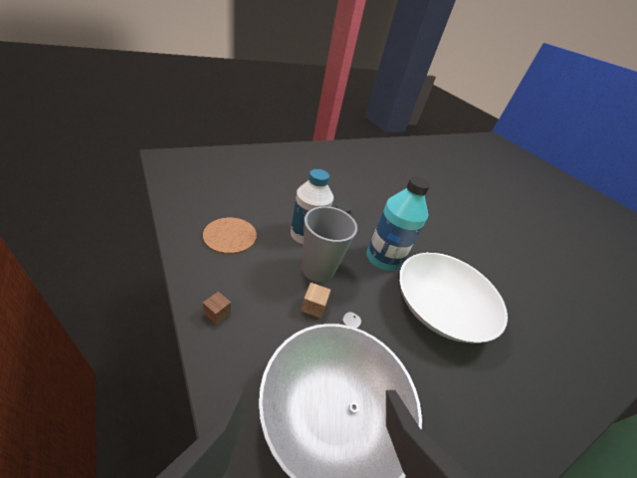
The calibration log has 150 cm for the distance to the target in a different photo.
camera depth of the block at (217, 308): 38 cm.
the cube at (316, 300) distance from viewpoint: 41 cm.
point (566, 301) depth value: 55 cm.
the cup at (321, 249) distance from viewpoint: 41 cm.
